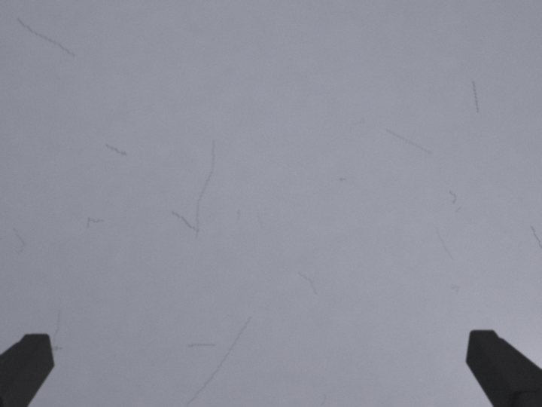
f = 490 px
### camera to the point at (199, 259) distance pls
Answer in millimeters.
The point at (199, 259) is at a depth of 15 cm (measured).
150

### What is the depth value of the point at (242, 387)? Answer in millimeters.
156

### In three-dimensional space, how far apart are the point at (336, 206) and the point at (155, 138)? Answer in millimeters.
61

